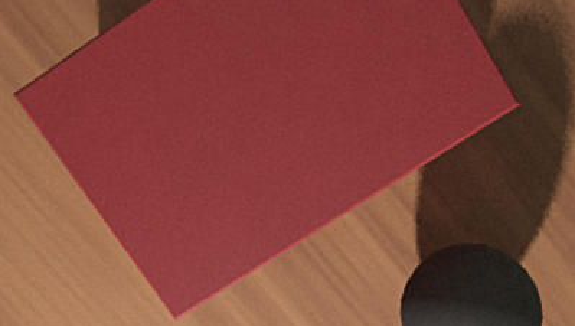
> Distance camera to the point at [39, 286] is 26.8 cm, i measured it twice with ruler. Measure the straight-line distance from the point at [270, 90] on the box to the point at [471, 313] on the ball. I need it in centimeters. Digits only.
9.9
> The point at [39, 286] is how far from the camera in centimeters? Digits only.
26.8
